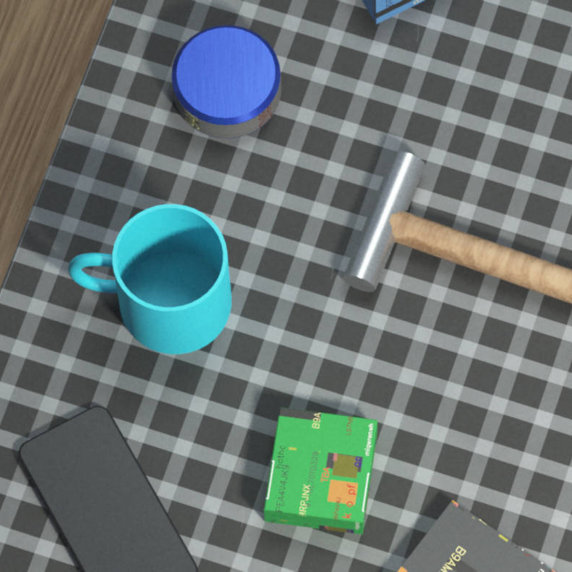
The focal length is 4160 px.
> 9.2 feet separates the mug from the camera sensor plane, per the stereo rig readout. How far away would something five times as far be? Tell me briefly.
That comes to 46 feet.
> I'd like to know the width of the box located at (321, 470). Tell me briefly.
0.2 feet wide.
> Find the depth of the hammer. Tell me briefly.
The depth is 9.1 feet.
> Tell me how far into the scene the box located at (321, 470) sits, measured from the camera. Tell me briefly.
It's 9 feet away.
